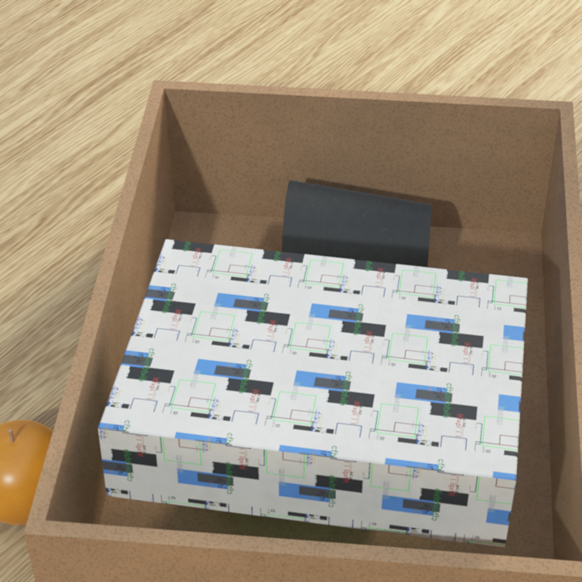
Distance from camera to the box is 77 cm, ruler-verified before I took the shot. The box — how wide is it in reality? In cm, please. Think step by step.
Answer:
Distance = 77.0 cm (from the question)
Endpoints: (122, 361), (519, 413)
Apparent size = √((519 - 122)² + (413 - 361)²) = 400 px
Focal length ≈ 1410 px
True size = distance · apparent size / focal length = 77.0 · 400 / 1410 = 21.8 cm
